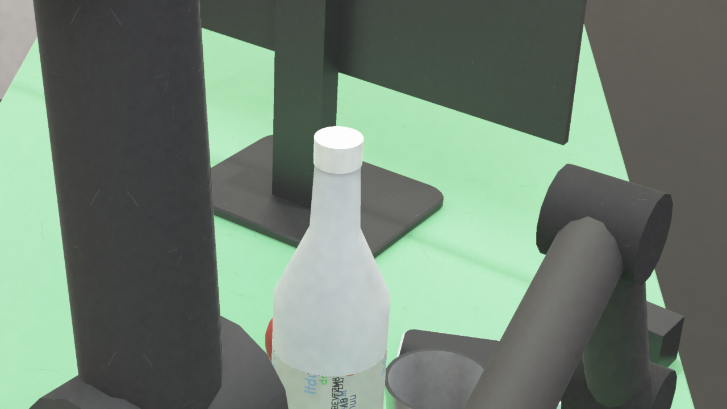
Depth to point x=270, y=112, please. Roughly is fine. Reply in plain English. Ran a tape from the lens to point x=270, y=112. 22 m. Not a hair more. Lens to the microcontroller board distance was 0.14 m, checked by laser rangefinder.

22 m can't be right. It looks like about 1.58 m.

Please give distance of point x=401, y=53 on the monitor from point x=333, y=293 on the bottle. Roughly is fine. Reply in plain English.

My estimate is 0.43 m.

